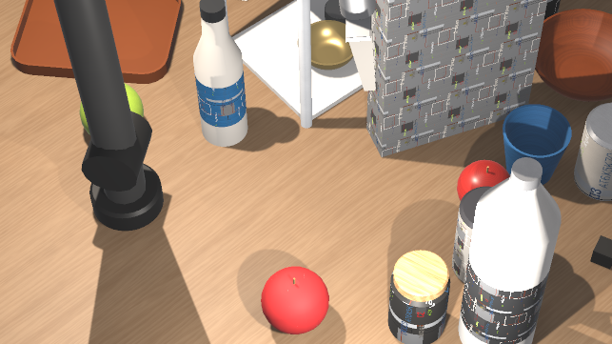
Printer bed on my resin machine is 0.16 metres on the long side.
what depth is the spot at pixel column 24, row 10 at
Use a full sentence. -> The spot at pixel column 24, row 10 is at a depth of 1.87 metres.
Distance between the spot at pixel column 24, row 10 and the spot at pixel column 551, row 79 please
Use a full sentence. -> Between the spot at pixel column 24, row 10 and the spot at pixel column 551, row 79, the distance is 0.72 metres.
